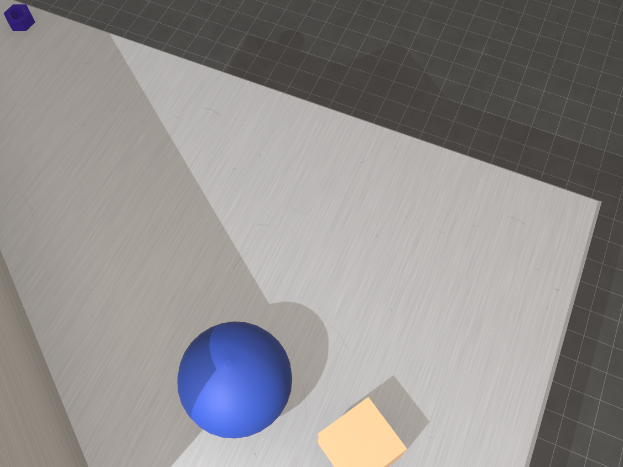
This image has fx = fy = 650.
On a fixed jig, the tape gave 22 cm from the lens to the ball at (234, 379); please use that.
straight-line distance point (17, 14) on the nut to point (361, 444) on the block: 29 cm.
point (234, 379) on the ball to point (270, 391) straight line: 1.4 cm.
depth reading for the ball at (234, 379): 22 cm.
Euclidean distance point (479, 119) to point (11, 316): 132.6 cm.
